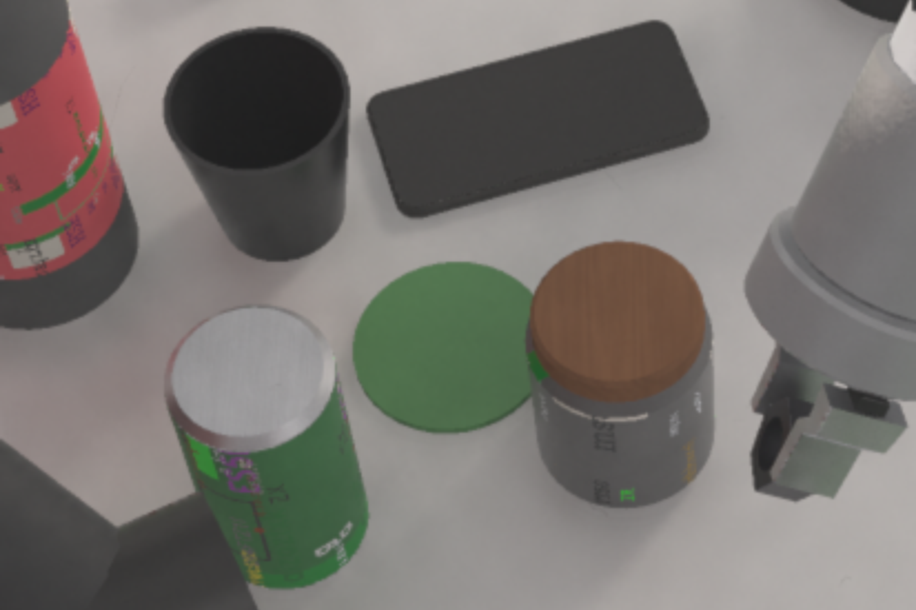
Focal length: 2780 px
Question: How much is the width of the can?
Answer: 2.5in

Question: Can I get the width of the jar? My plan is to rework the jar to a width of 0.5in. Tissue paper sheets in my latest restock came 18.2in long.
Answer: 2.9in

